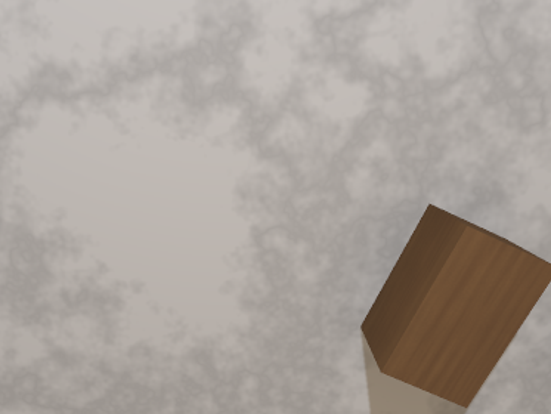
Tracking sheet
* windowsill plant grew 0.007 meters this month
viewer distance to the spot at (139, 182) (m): 0.208
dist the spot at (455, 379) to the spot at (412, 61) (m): 0.133
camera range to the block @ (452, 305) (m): 0.182
